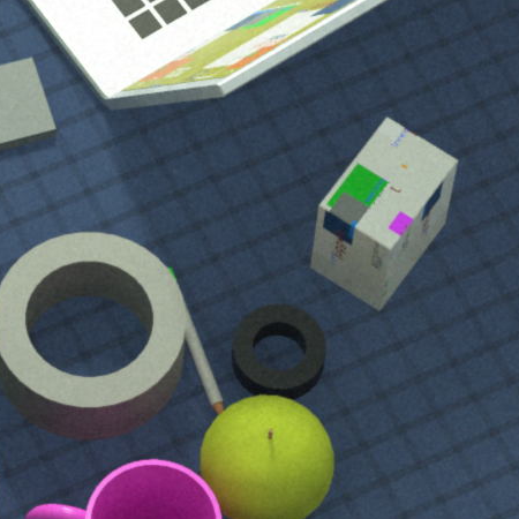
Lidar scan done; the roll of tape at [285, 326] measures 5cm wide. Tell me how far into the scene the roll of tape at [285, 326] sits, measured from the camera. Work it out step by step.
Real size ≈ 5.0 cm, as given
Edge pixels: (233, 345), (324, 356)
Apparent size = √((324 - 233)² + (356 - 345)²) = 92 px
Focal length ≈ 3640 px
Depth = focal length · real size / apparent size = 3640 · 5.0 / 92 = 197.8 cm
